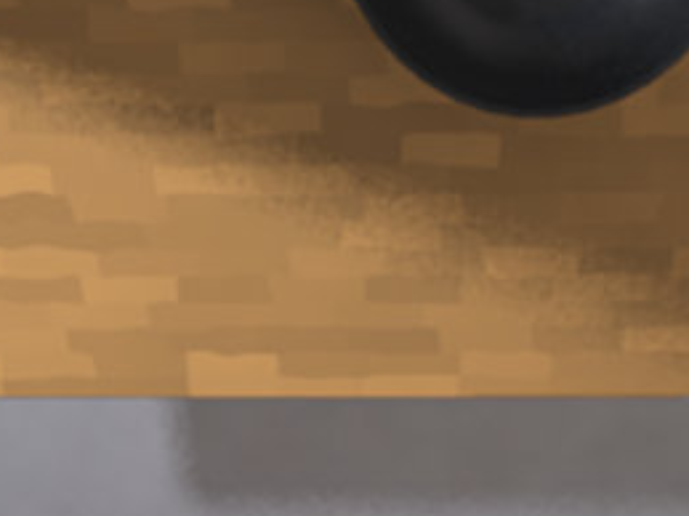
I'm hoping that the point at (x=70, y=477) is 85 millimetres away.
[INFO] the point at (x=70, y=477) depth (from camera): 1452 millimetres
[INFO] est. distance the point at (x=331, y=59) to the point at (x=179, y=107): 63 millimetres
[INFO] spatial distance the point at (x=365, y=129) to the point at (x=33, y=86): 129 millimetres
